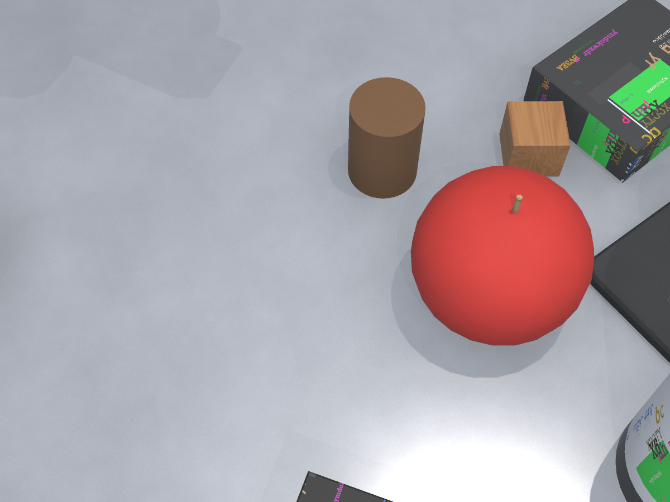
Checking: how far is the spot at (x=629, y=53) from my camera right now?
48.4 centimetres.
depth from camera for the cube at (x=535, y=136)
45.6 centimetres.
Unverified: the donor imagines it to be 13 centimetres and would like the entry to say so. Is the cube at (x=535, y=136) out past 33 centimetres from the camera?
Yes.
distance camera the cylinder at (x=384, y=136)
42.7 centimetres.
